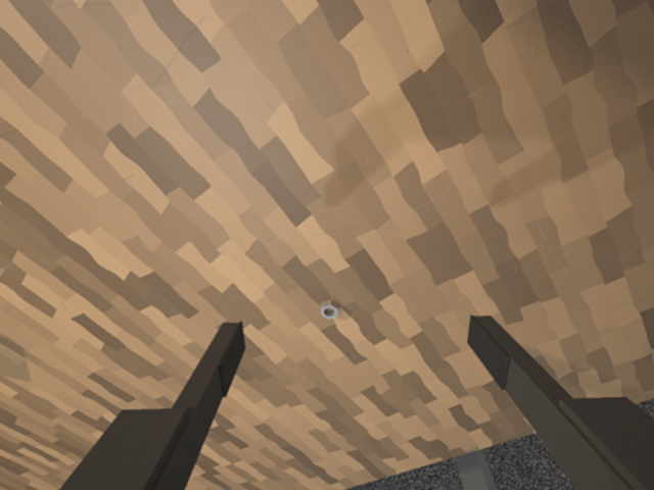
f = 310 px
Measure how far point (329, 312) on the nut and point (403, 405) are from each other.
13.9 cm.
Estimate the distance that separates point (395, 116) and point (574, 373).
27.5 cm.
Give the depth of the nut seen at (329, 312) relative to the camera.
24.7 cm.
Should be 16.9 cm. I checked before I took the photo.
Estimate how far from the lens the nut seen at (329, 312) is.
16.9 cm.
